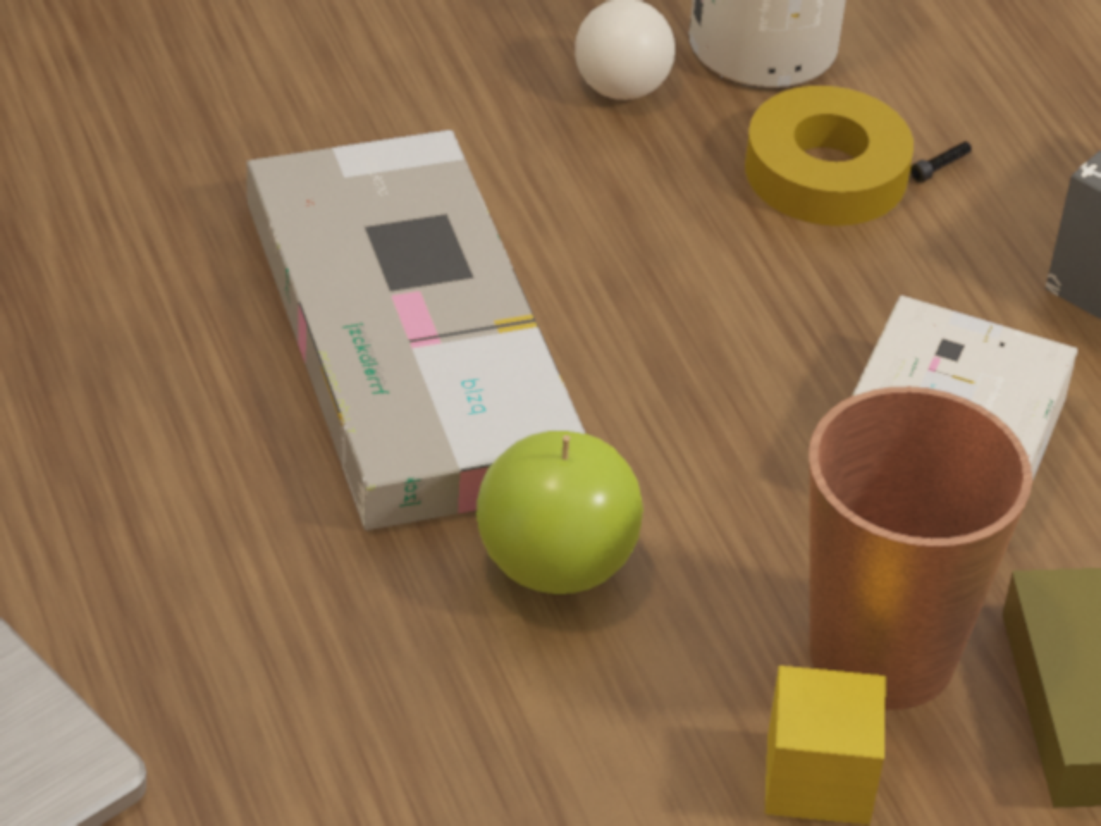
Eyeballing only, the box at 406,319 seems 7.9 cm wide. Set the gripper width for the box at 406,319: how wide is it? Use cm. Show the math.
Depth ≈ 123.0 cm
Endpoints: (304, 356), (516, 279)
Size in pixels = √((516 - 304)² + (356 - 279)²) = 226 px
Focal length ≈ 3150 px
Actual size = depth × size in pixels / focal length = 123.0 × 226 / 3150 = 8.8 cm
